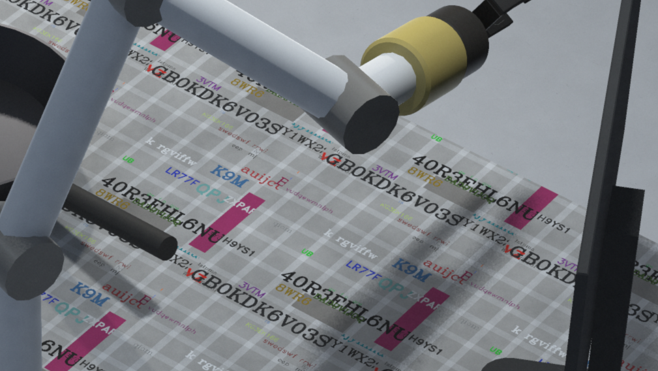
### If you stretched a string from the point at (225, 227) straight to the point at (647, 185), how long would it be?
117 centimetres

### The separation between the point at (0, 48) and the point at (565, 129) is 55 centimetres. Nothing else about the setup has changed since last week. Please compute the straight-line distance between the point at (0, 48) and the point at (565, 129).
55 centimetres

